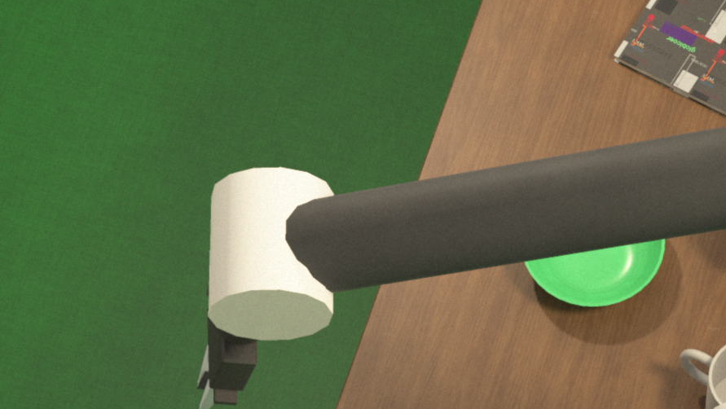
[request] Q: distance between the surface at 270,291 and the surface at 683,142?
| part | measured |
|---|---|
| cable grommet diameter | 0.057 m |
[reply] ~0.36 m
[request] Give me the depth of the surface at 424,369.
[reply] ~3.04 m
